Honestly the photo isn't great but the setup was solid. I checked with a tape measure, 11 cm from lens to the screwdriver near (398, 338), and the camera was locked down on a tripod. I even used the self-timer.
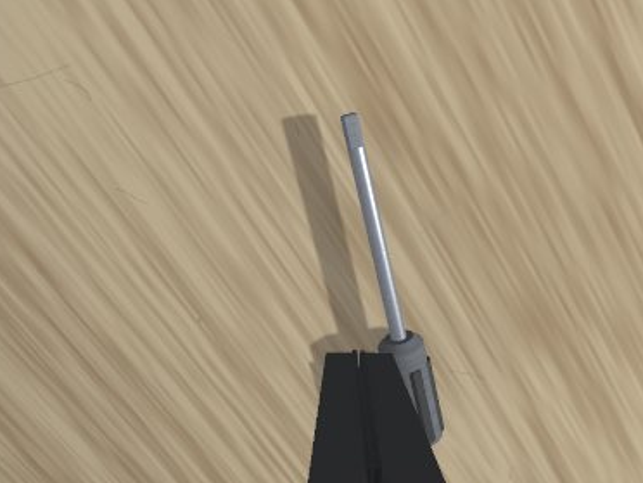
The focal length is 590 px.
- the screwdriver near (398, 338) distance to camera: 11 cm
